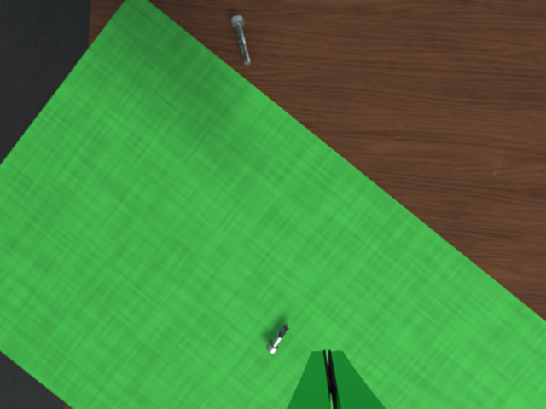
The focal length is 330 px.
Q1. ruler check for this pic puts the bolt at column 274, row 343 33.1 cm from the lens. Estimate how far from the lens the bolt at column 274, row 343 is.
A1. The depth of the bolt at column 274, row 343 is 33.1 cm.

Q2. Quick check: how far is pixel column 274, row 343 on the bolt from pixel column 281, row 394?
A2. As the crow flies, pixel column 274, row 343 on the bolt to pixel column 281, row 394 is 5.9 cm.

